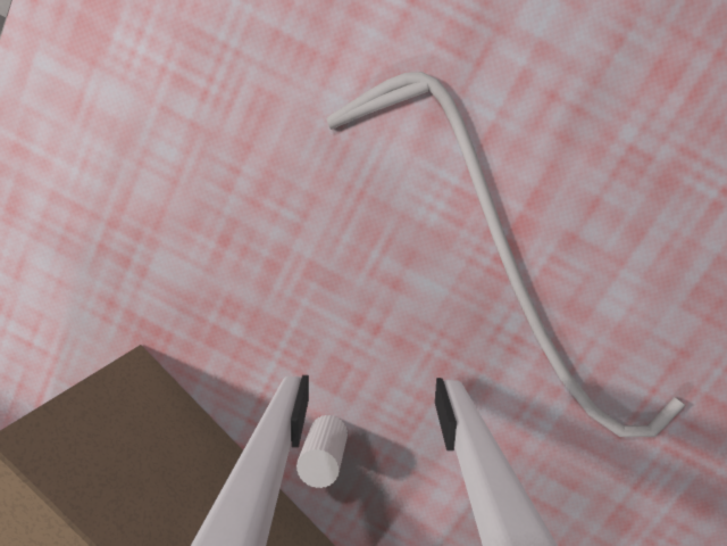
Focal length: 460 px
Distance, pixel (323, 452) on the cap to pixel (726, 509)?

Close to 171 mm.

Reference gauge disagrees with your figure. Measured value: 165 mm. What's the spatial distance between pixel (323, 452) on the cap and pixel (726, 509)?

165 mm

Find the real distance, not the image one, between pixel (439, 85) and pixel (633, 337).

119 mm

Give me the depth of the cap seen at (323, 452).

The depth is 169 mm.

